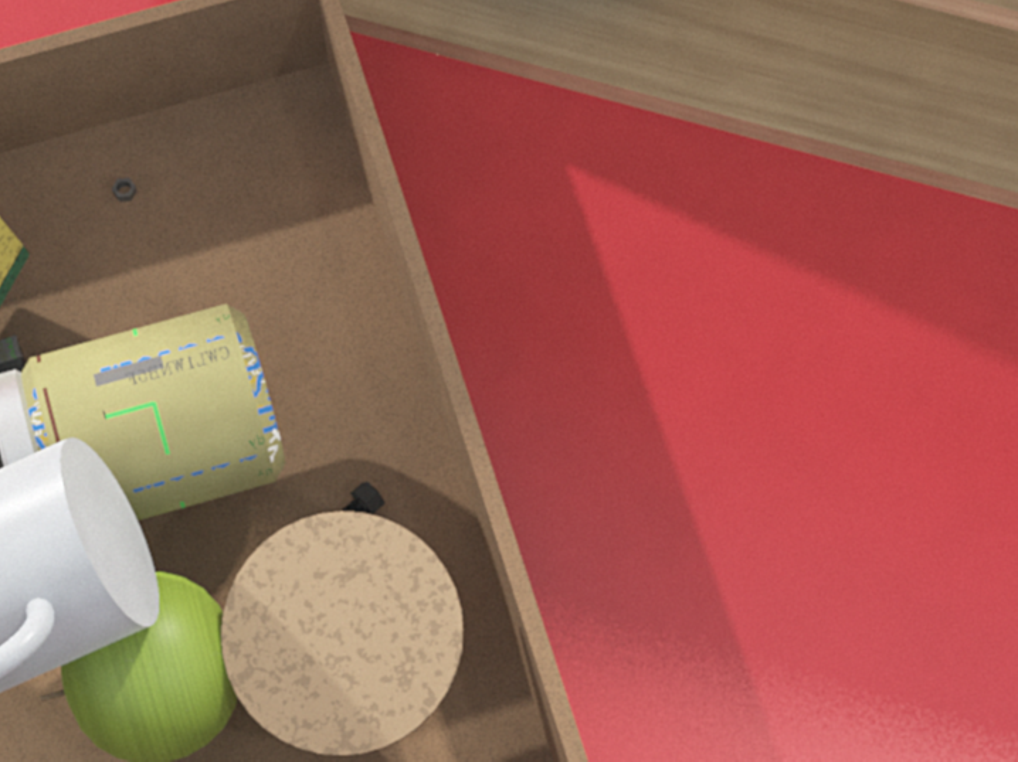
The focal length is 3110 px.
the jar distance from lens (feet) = 4.1
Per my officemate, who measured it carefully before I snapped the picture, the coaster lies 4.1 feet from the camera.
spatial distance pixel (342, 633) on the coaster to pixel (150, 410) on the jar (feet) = 0.4
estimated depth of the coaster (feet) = 4.1
